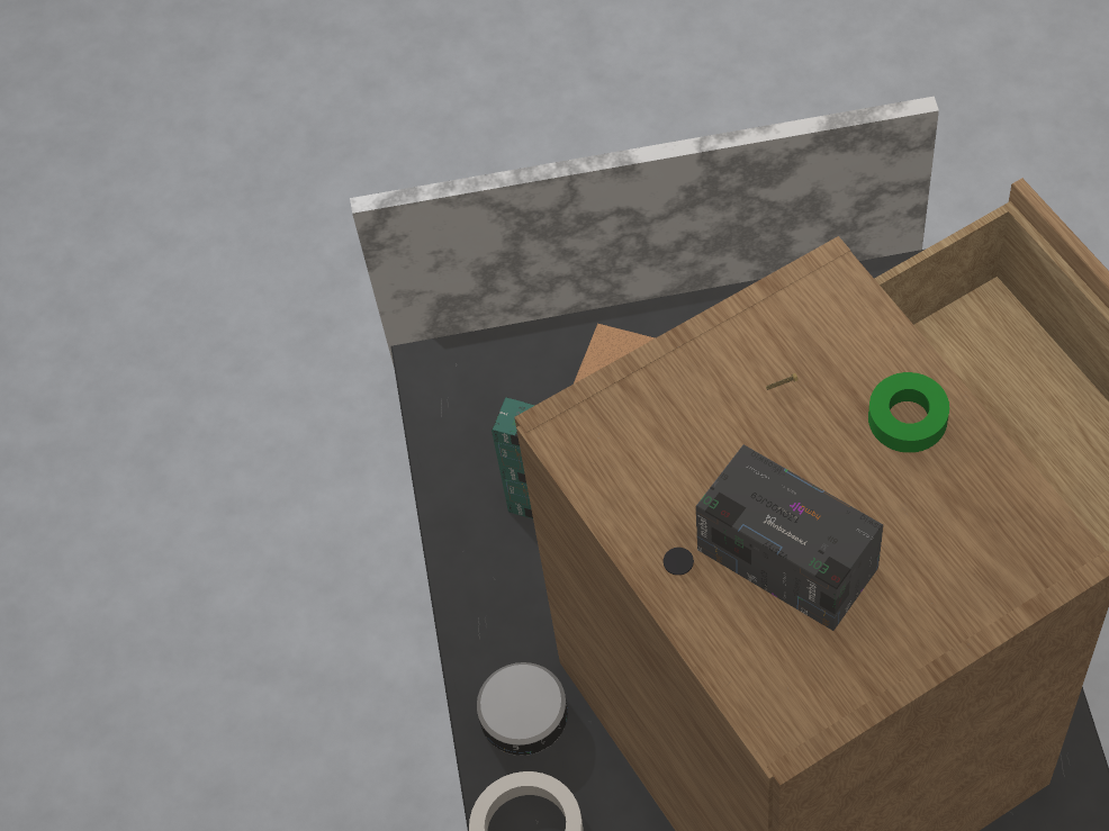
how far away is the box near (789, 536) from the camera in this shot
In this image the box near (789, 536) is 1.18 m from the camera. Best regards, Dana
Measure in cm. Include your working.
Depth = 118.0 cm (from the question)
Answer: 118.0 cm
